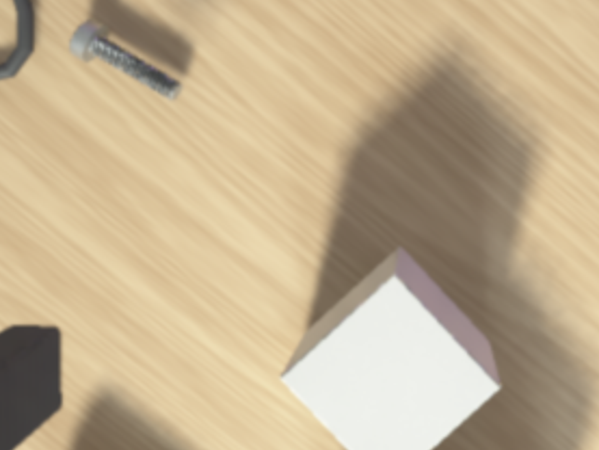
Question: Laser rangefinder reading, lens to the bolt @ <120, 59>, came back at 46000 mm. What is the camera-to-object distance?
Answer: It looks closer to 177 mm, so I'd double-check that 46000 mm.

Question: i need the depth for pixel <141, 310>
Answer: 192 mm.

